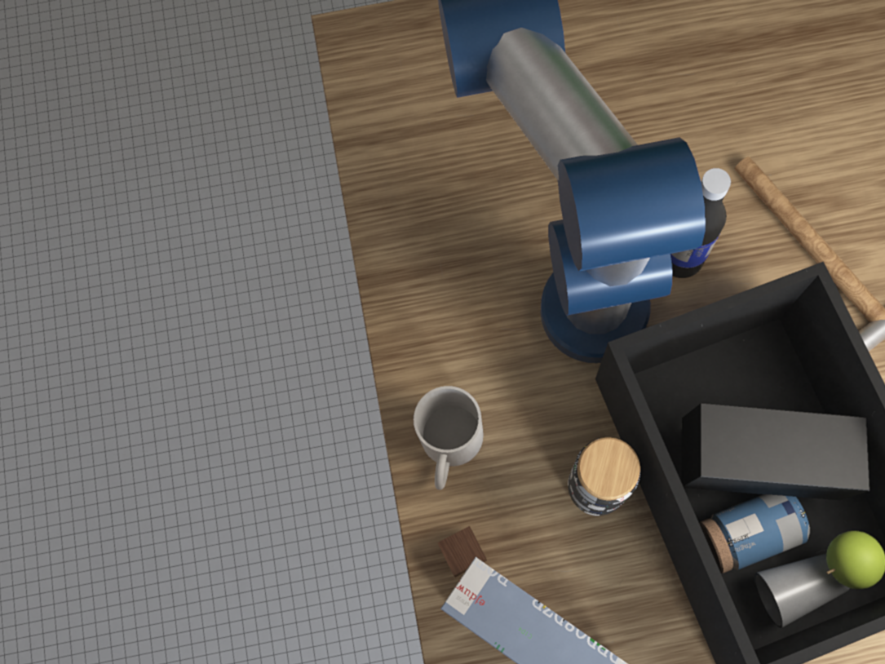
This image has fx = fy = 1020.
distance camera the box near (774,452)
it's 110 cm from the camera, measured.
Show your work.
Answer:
Distance ≈ 110.0 cm (as stated)
So the depth is 110.0 cm.
